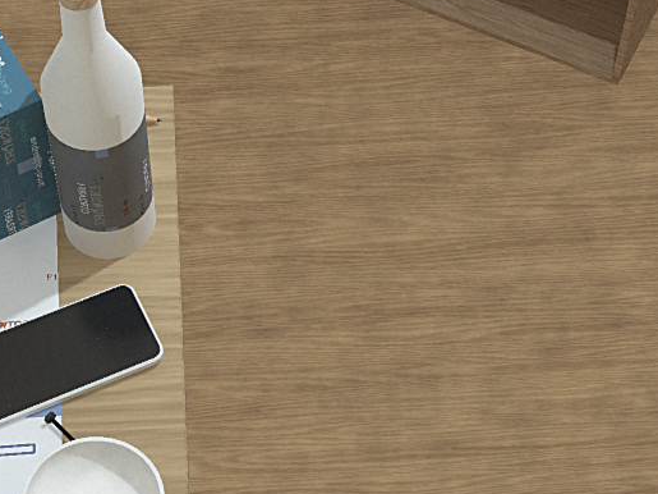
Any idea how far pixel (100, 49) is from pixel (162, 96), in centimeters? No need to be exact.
28 centimetres
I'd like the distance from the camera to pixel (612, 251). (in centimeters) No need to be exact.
263 centimetres
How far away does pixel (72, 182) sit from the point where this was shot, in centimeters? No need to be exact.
147 centimetres
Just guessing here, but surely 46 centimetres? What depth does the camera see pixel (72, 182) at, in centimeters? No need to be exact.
147 centimetres
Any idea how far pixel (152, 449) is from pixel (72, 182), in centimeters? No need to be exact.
22 centimetres
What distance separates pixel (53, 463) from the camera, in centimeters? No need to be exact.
142 centimetres
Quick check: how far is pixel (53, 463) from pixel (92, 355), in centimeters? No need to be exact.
10 centimetres
